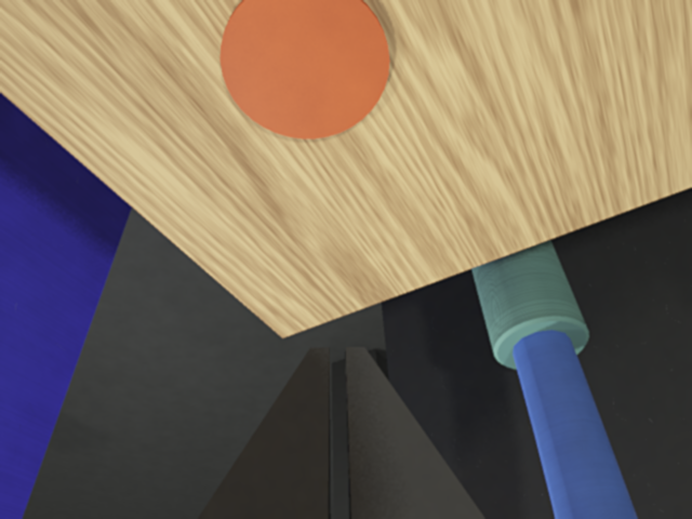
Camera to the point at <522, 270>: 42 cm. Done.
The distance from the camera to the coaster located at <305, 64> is 25 cm.
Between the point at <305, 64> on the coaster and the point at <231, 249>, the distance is 14 cm.
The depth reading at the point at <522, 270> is 42 cm.
